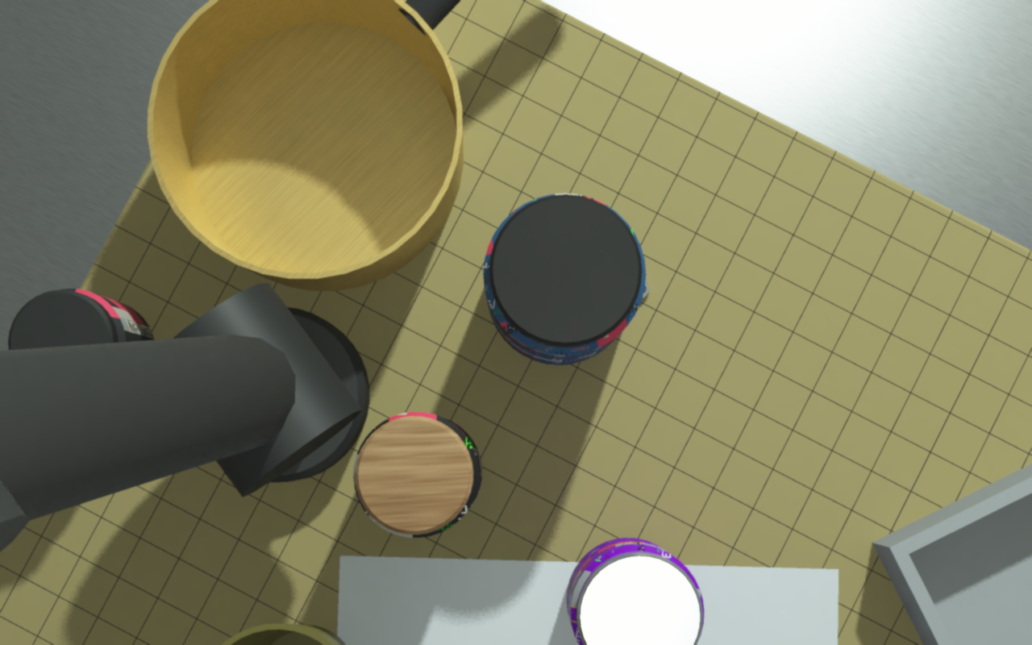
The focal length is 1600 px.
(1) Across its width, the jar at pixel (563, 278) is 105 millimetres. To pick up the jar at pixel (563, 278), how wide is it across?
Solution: It's 105 millimetres.
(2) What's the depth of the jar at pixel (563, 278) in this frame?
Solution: It's 956 millimetres away.
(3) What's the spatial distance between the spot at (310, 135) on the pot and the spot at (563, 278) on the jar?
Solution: It comes to 255 millimetres.
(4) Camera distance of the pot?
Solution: The camera is 1113 millimetres from the pot.
